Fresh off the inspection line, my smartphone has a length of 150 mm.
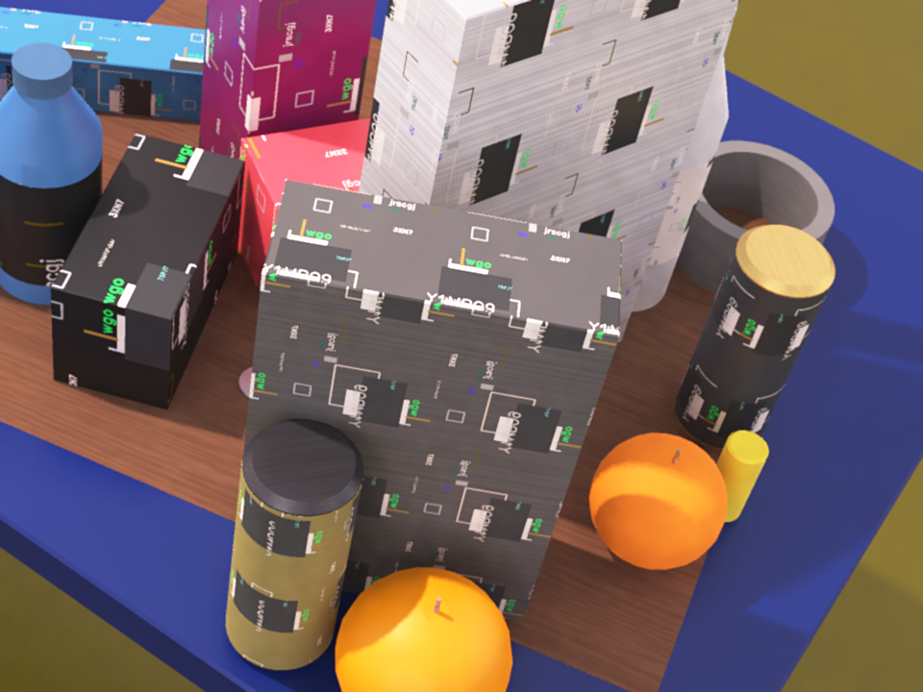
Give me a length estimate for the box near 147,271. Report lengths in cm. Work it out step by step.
Distance from the camera ≈ 90.1 cm
Opposite edges: (91, 389), (197, 148)
Span in pixels = √((197 − 91)² + (389 − 148)²) = 263 px
Focal length ≈ 1640 px
Real span = distance from the camera × span in pixels ÷ focal length = 90.1 × 263 ÷ 1640 = 14.4 cm
